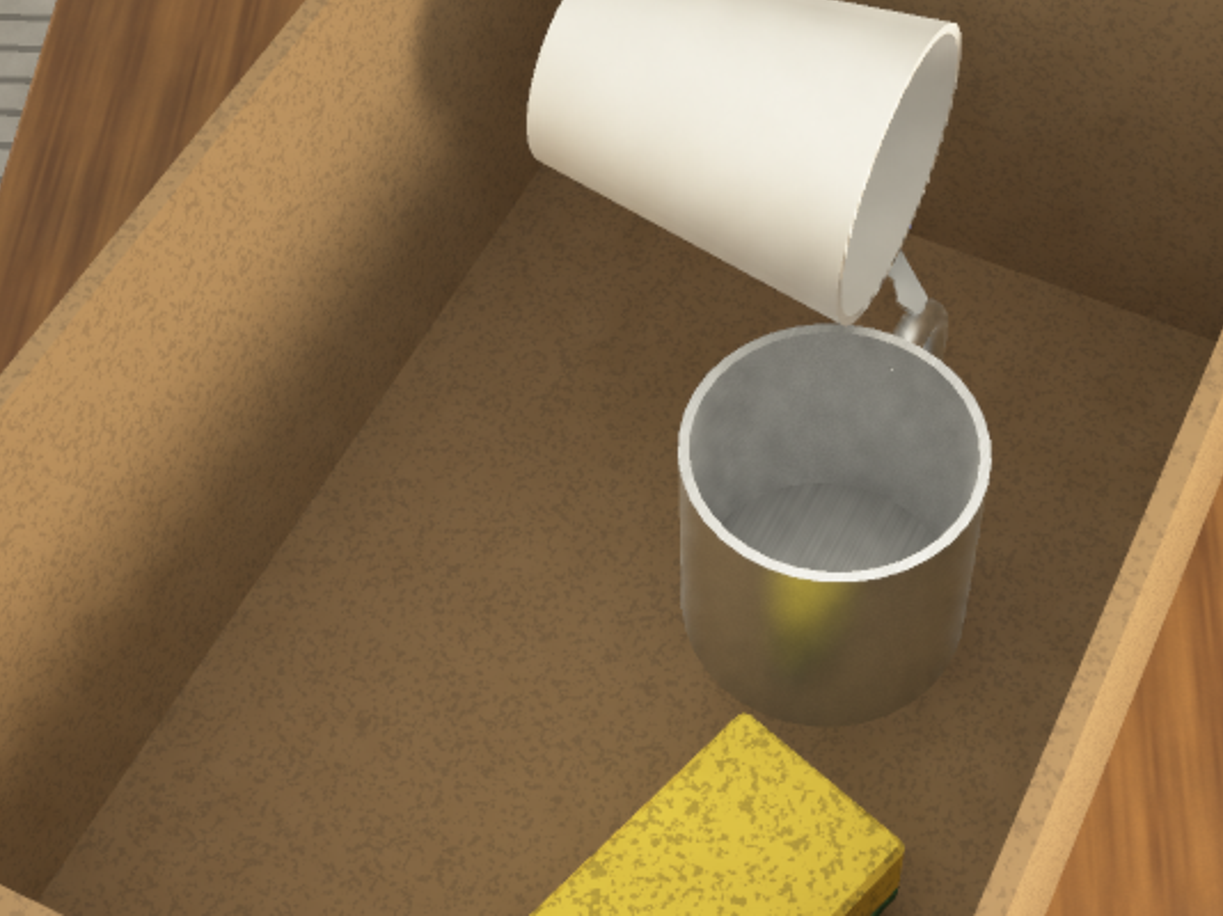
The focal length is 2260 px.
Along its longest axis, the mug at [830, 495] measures 115 millimetres.
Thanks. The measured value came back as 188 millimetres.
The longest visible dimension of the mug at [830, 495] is 188 millimetres.
